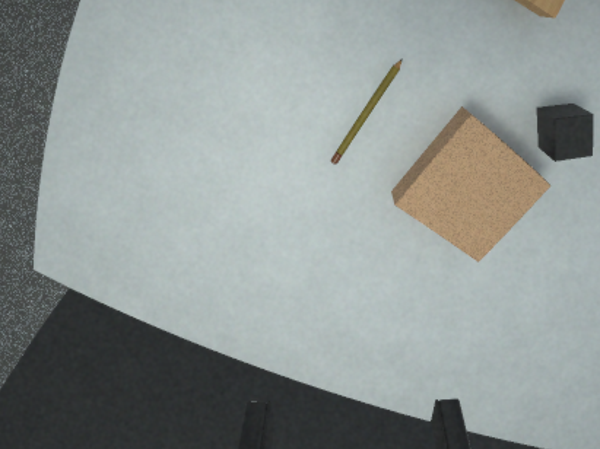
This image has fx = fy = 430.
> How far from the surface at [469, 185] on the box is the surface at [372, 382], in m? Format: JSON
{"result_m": 0.31}
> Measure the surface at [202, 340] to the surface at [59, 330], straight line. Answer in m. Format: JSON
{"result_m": 0.298}
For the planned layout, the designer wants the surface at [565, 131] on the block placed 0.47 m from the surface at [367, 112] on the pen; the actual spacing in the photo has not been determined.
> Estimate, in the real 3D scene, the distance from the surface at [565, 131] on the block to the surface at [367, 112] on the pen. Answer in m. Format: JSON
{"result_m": 0.178}
